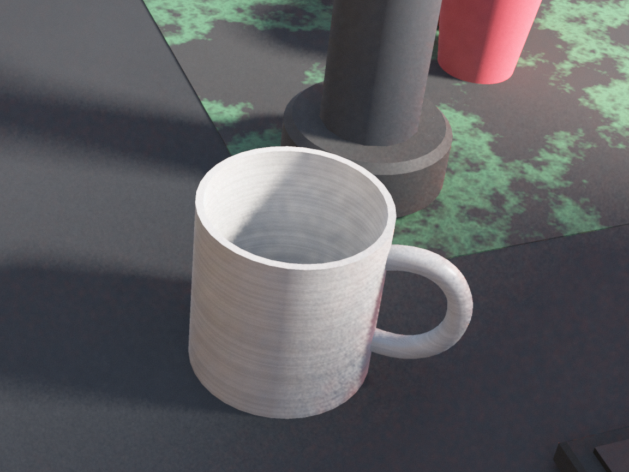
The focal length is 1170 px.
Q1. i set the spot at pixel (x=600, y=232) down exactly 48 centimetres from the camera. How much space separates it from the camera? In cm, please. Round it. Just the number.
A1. 48

